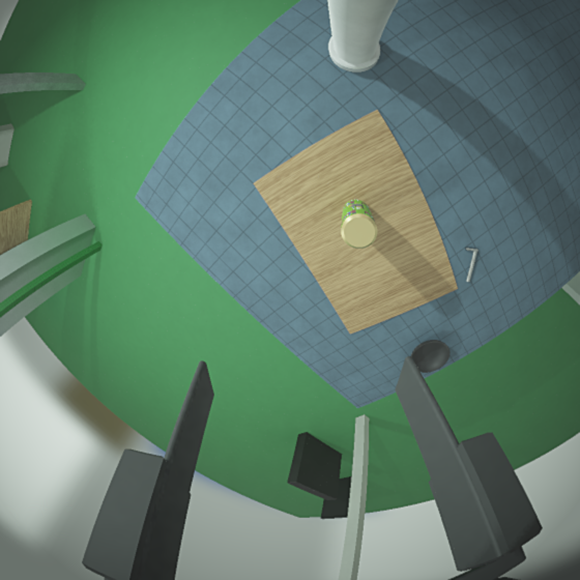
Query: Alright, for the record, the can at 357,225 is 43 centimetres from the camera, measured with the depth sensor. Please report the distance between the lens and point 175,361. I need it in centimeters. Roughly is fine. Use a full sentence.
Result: The distance from the camera to point 175,361 is 240 centimetres.
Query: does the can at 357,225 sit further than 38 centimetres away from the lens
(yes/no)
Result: yes
